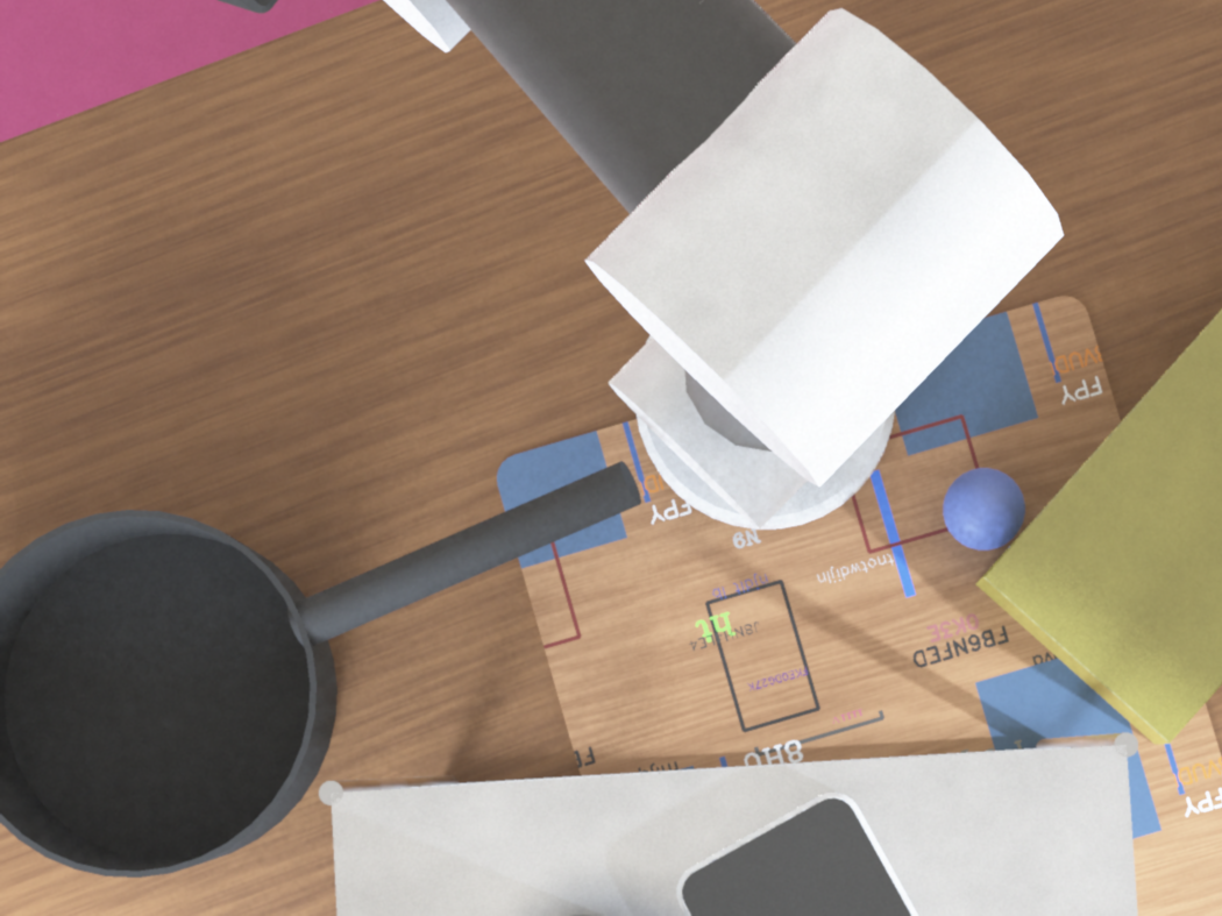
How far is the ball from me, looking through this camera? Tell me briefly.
About 1.74 m from the camera.

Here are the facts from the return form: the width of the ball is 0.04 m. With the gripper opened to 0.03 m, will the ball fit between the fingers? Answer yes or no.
No.

